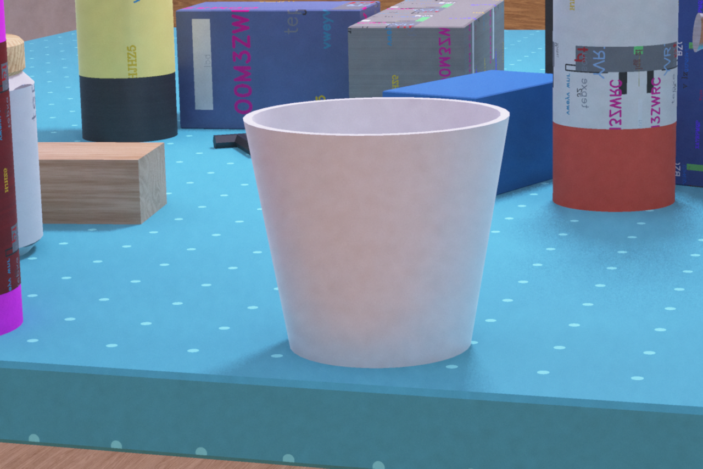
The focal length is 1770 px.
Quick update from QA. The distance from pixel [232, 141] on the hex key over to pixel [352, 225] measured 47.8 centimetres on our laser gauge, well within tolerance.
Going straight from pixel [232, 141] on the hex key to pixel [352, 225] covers 47.8 centimetres.
